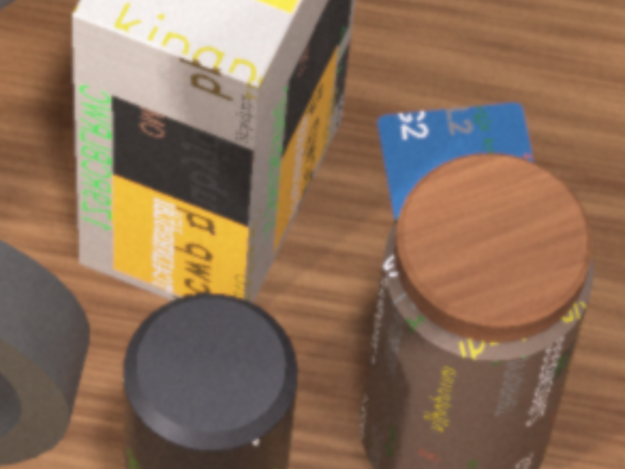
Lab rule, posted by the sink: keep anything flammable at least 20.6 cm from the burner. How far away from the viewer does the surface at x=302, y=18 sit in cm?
100.7 cm

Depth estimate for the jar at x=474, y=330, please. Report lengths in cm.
97.2 cm

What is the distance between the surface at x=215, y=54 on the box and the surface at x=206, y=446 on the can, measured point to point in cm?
12.1 cm

